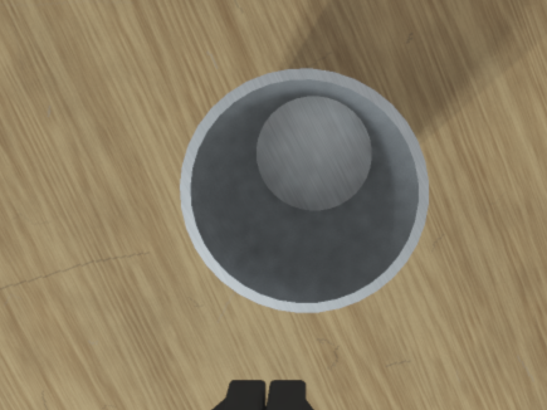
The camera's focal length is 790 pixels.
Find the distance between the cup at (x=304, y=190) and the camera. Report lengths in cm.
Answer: Approx. 31 centimeters.
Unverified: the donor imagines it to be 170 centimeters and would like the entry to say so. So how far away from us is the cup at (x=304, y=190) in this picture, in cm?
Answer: Approx. 31 centimeters.
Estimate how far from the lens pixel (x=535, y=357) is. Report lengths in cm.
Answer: Approx. 32 centimeters.
